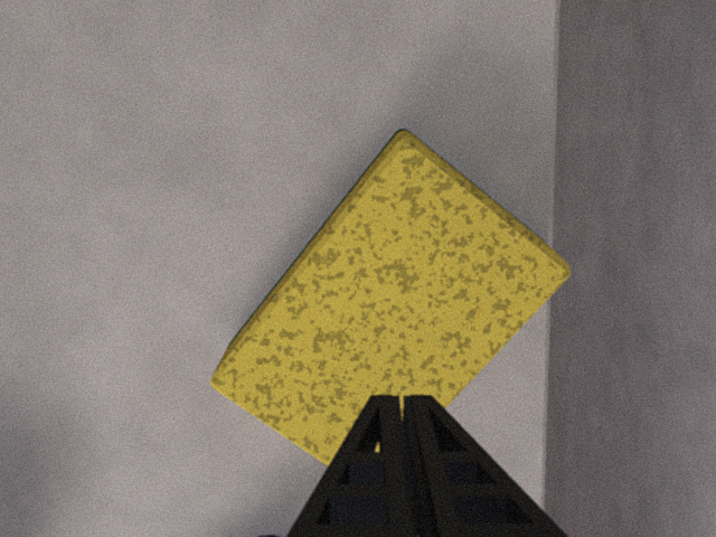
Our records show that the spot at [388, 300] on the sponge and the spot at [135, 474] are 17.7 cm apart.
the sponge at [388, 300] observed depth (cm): 25.8
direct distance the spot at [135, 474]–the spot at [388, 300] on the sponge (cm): 17.7
